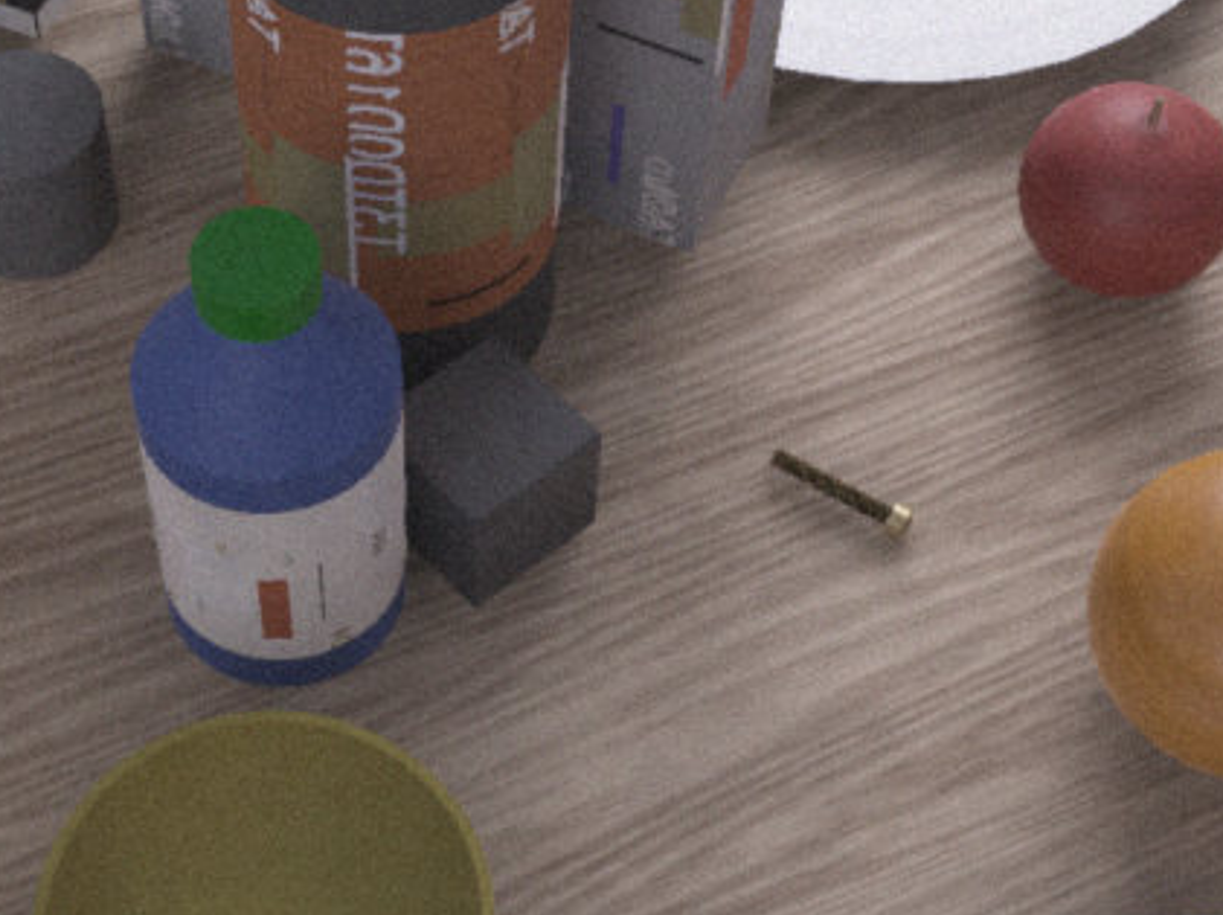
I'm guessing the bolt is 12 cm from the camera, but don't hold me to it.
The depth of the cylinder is 70 cm.
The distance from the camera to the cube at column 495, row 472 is 63.8 cm.
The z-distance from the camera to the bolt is 67.6 cm.
